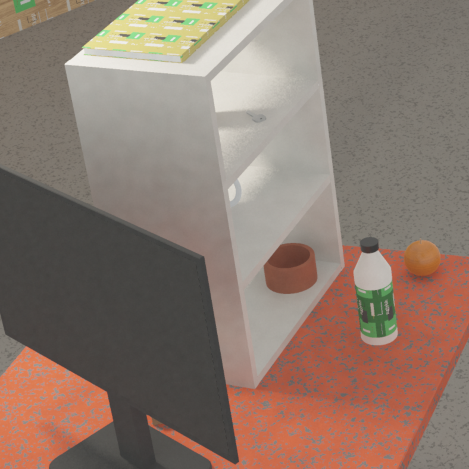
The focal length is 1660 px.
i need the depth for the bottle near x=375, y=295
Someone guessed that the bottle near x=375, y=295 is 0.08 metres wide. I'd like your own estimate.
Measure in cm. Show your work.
True size ≈ 6.0 cm
Endpoints: (356, 293), (393, 289)
Size in pixels = sqrt((393 - 356)^2 + (293 - 289)^2) = 37 px
Distance from the camera = focal length * true size / size in pixels = 1660 * 6.0 / 37 = 269.2 cm
